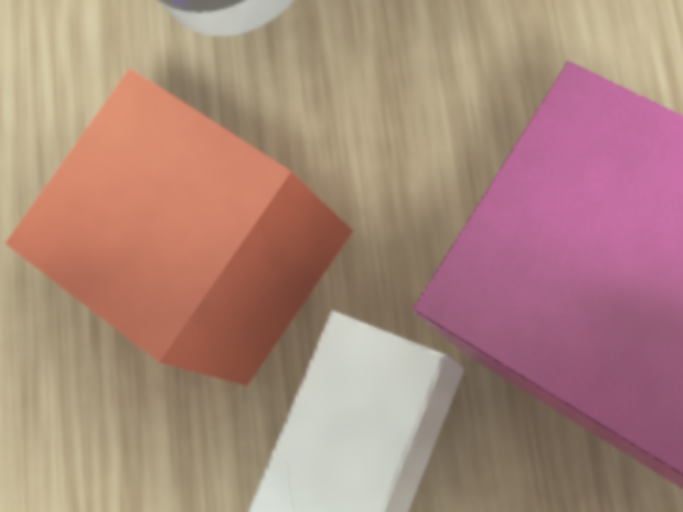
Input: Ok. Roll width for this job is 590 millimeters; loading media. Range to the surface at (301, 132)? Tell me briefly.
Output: The camera sees the surface at (301, 132) at a depth of 273 millimeters.
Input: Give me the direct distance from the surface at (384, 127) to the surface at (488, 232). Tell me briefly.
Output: Between the surface at (384, 127) and the surface at (488, 232), the distance is 93 millimeters.
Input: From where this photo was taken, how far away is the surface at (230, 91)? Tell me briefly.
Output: The z-distance from the camera to the surface at (230, 91) is 283 millimeters.
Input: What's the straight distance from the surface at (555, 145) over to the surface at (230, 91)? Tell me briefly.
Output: Between the surface at (555, 145) and the surface at (230, 91), the distance is 130 millimeters.
